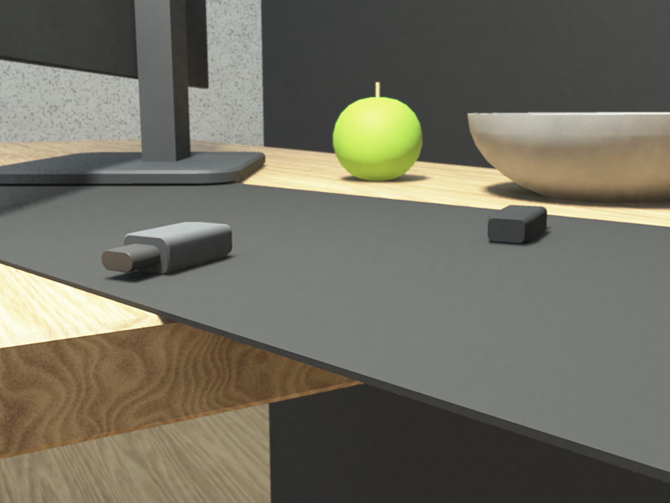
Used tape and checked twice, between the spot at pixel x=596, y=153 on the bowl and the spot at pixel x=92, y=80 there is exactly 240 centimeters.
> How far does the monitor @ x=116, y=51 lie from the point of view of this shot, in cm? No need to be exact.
51 centimeters.
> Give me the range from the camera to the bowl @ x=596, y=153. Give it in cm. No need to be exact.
37 centimeters.
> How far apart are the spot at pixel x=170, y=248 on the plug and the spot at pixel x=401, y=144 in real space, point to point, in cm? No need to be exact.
31 centimeters.
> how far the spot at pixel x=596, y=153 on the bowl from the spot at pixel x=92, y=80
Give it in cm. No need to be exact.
240 centimeters.
